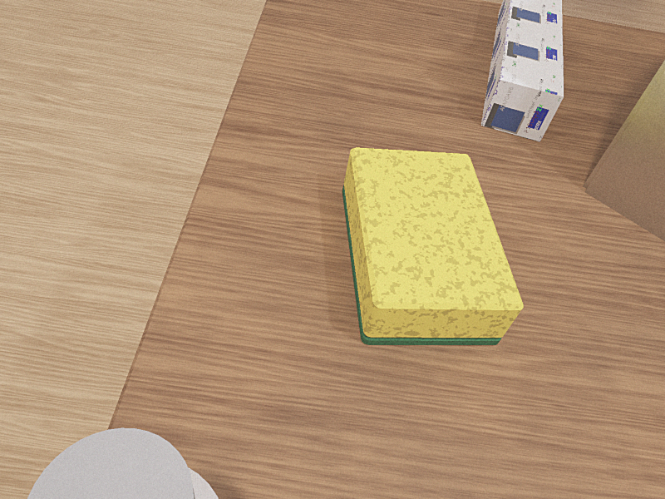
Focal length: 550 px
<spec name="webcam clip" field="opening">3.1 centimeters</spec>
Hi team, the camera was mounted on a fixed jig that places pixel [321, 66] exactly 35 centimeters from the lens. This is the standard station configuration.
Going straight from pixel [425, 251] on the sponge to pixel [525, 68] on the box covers 16.2 centimeters.
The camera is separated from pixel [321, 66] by 35 centimeters.
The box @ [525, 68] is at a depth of 31.8 centimeters.
